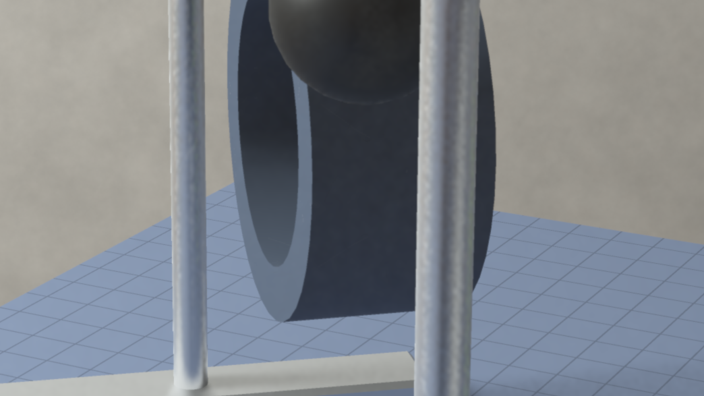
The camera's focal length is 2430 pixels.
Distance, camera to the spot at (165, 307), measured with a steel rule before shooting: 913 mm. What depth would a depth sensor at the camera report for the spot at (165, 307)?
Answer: It's 913 mm away.
